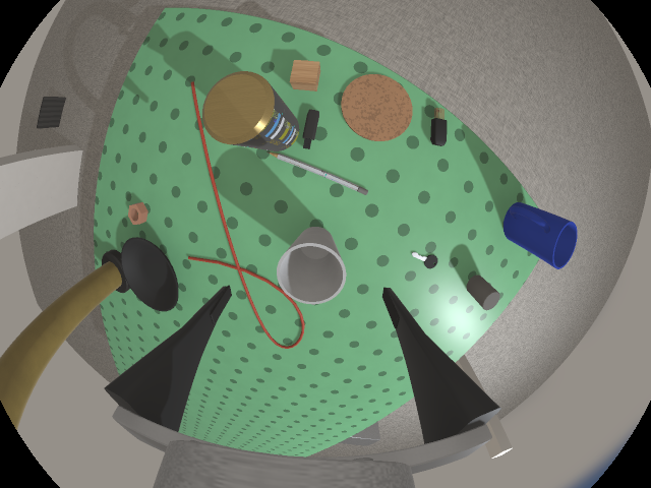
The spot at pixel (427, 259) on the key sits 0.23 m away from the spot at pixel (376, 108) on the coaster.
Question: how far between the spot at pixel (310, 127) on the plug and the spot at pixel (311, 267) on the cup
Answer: roughly 0.182 m

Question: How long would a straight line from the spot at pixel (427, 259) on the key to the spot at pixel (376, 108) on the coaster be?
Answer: 0.23 m

